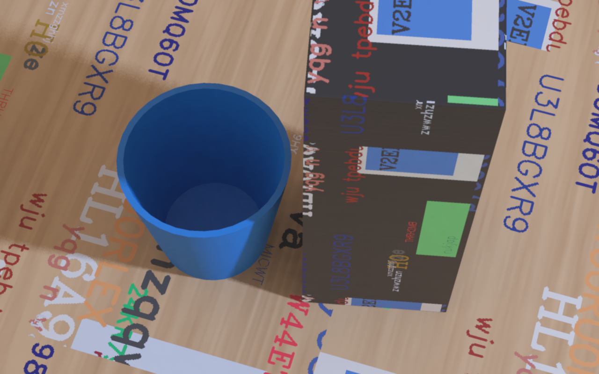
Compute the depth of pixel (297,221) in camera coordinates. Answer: Approx. 62.8 centimetres
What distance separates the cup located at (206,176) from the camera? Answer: Approx. 62.8 centimetres
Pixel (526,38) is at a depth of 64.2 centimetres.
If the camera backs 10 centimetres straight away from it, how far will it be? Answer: 74.2 centimetres
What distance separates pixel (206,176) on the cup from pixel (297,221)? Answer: Approx. 4.8 centimetres
